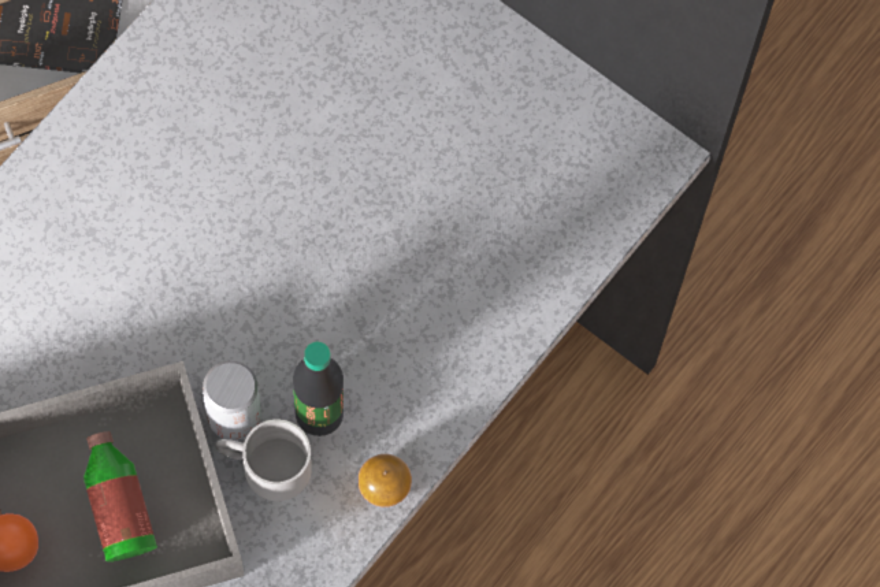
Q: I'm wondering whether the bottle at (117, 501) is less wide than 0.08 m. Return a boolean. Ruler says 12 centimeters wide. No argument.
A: false
